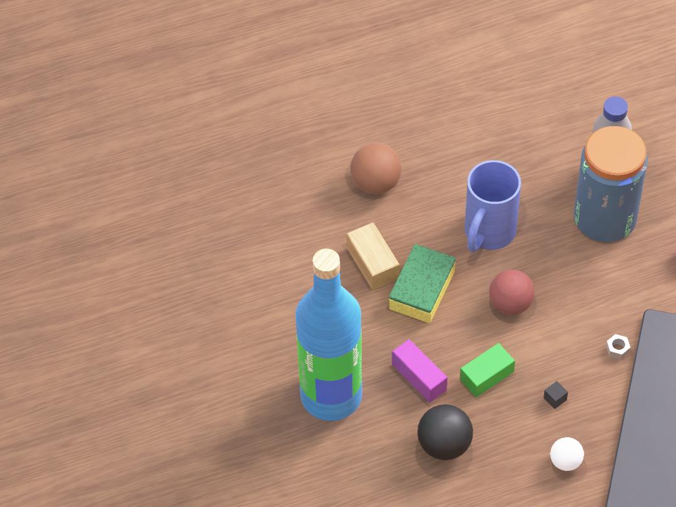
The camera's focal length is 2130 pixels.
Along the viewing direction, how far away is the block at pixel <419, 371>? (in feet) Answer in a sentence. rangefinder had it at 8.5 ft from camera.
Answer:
It's 8.5 ft away.
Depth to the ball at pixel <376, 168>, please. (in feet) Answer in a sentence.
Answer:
It's 8.9 ft away.
